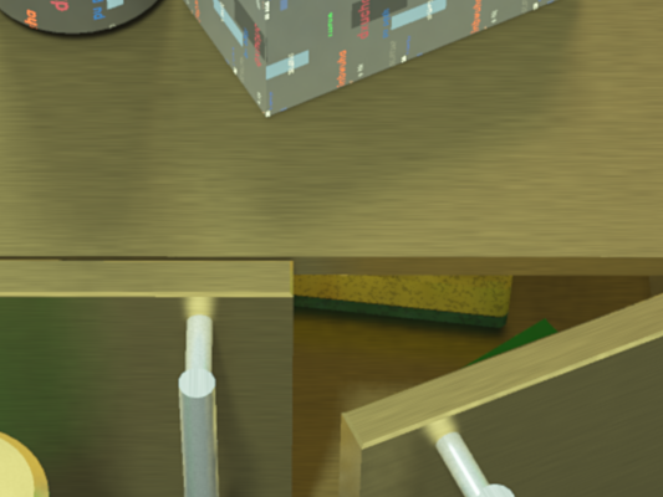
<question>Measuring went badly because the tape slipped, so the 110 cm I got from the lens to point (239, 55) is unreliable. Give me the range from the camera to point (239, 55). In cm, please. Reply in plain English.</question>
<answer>Depth: 80.7 cm.</answer>
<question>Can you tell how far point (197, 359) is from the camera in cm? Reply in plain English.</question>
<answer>I'd say 76 cm.</answer>
